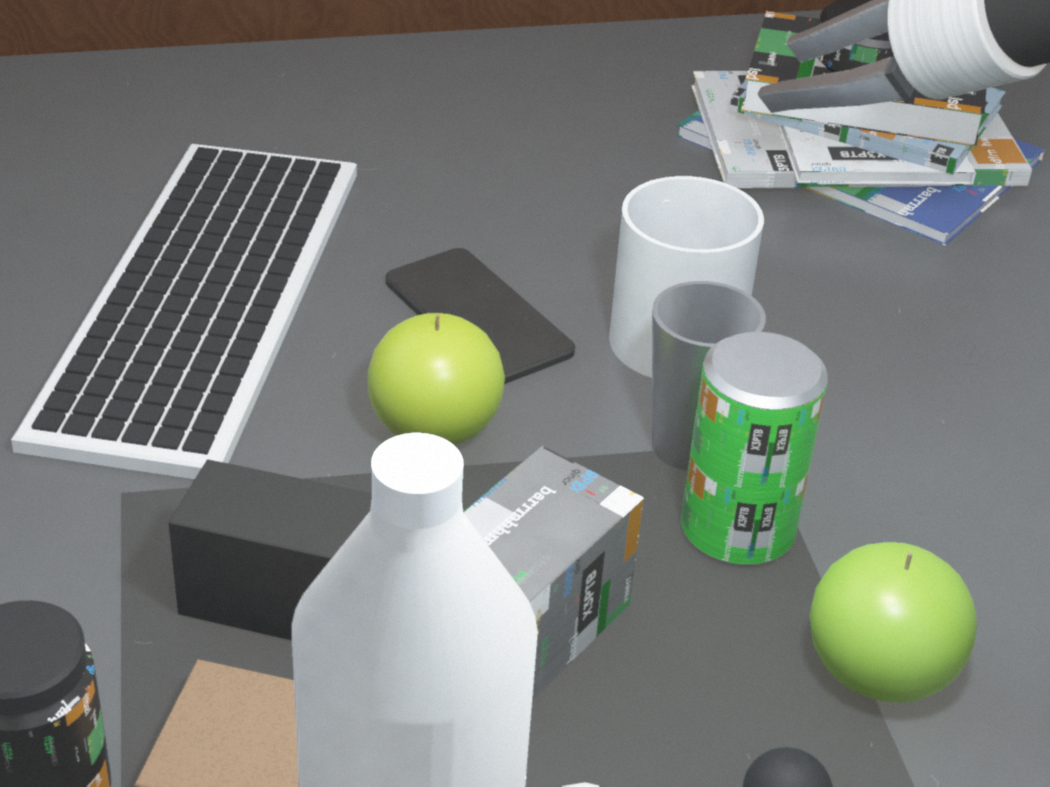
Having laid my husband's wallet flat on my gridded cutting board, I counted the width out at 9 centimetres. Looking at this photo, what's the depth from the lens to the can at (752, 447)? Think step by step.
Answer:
True size ≈ 6.4 cm
Opposite edges: (693, 436), (810, 460)
Apparent size = √((810 − 693)² + (460 − 436)²) = 119 px
Focal length ≈ 1720 px
Depth = focal length × true size / apparent size = 1720 × 6.4 / 119 = 92.5 cm
